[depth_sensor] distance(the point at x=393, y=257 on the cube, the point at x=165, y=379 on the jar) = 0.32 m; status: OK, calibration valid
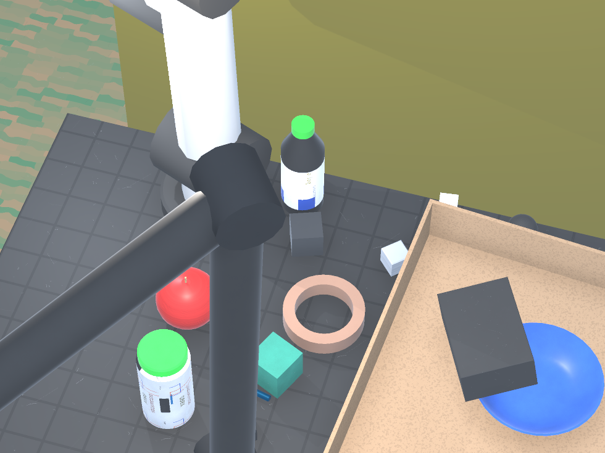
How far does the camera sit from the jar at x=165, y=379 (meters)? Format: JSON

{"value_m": 1.73}

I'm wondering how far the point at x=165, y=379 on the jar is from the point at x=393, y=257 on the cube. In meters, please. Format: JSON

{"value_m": 0.32}

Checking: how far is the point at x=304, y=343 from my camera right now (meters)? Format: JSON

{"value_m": 1.86}

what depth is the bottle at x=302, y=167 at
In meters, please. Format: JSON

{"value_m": 1.9}

